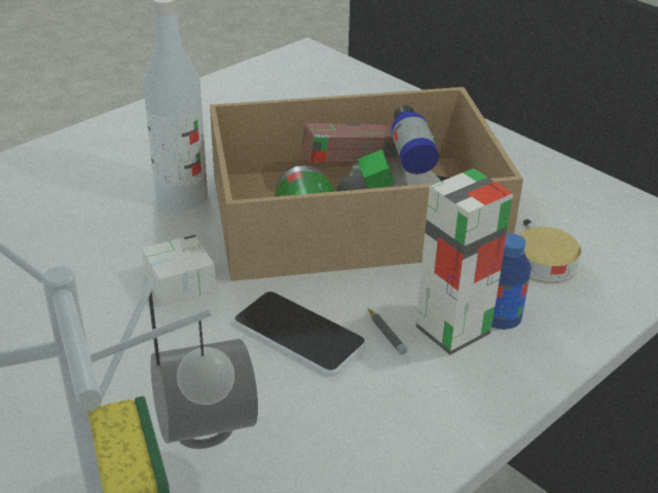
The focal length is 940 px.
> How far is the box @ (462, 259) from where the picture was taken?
About 102.6 centimeters
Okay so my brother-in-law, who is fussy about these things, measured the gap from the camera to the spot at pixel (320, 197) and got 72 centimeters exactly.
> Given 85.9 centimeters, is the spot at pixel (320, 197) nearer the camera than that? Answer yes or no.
Yes
